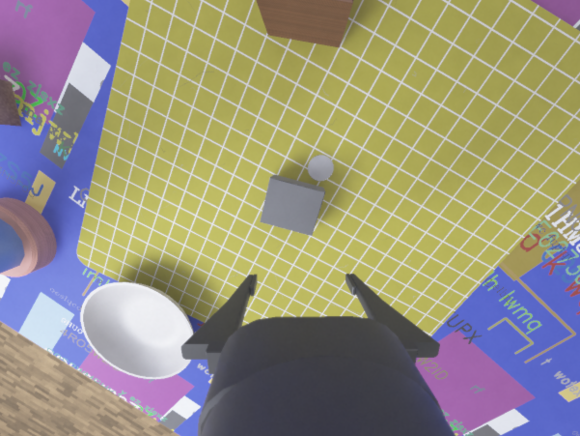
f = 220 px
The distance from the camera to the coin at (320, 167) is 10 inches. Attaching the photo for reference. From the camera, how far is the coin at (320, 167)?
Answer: 10 inches.
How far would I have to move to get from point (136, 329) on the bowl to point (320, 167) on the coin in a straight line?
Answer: About 14.6 inches.
